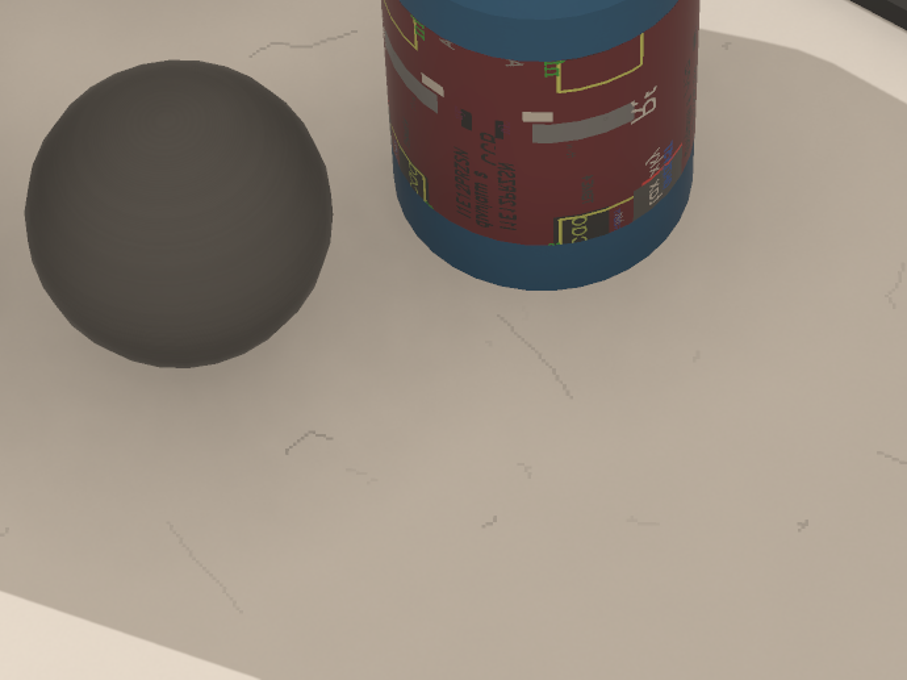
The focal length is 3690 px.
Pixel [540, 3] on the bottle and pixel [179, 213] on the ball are 0.075 m apart.
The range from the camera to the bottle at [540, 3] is 0.635 m.
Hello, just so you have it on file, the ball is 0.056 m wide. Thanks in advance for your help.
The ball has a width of 0.056 m.
